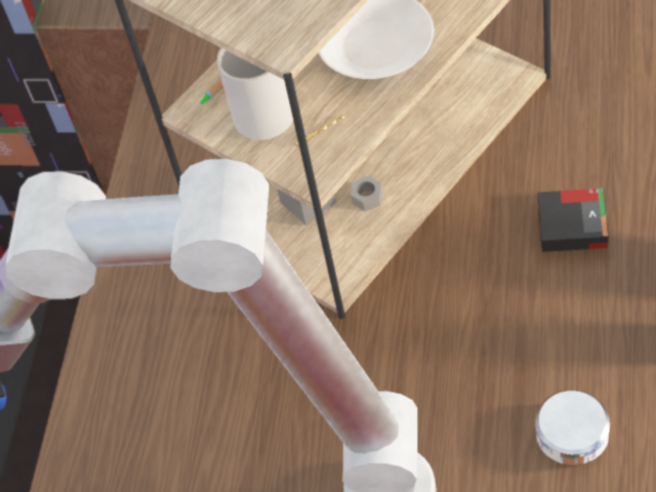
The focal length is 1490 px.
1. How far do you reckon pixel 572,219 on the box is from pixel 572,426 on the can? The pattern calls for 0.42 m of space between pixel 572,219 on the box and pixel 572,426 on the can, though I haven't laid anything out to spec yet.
around 0.3 m
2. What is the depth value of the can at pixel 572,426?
around 1.73 m
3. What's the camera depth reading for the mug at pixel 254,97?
around 1.71 m
